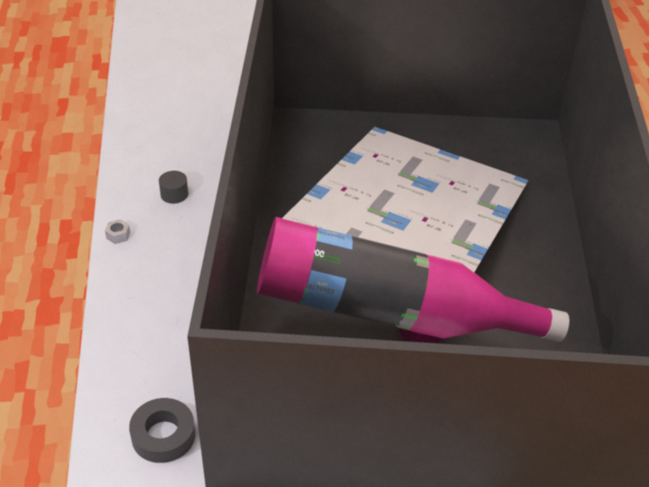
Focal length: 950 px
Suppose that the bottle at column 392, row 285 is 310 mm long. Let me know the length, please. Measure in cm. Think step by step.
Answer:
Actual size ≈ 31.0 cm (given)
So the length is 31.0 cm.
